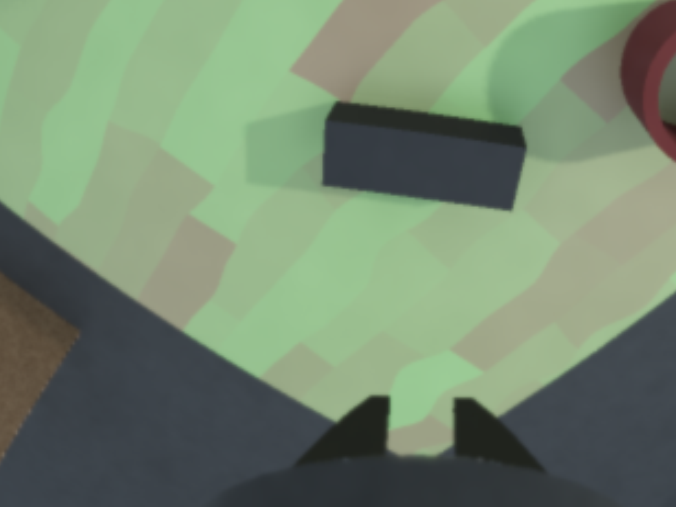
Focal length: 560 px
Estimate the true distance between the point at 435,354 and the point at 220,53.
11.2 in
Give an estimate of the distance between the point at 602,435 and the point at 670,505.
25.2 in
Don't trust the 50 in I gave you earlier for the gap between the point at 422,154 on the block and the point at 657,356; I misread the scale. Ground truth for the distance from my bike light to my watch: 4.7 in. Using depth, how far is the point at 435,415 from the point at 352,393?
3.1 in
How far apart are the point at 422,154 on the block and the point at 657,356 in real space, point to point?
51.5 in
